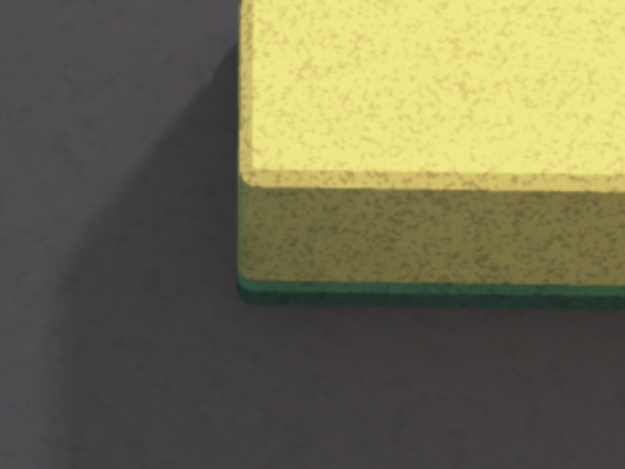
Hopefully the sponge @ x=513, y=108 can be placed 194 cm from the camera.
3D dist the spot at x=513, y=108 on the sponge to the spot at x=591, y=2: 2.6 cm
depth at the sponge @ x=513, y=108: 94.1 cm
